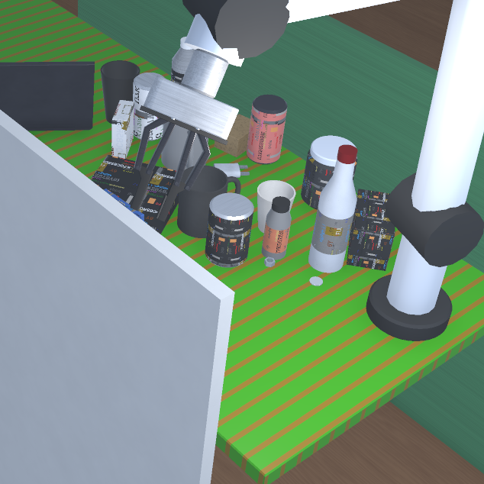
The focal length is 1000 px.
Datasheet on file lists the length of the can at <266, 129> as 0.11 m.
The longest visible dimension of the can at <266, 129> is 0.11 m.
